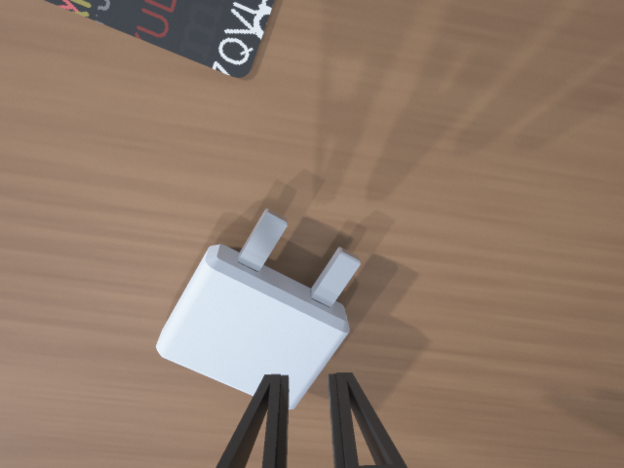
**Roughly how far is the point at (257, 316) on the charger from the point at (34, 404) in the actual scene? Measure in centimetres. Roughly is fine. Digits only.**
8

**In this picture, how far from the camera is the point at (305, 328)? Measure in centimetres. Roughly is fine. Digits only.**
13

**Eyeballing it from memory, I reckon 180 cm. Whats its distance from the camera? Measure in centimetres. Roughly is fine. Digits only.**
13

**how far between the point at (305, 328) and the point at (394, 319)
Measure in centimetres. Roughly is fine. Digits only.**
3

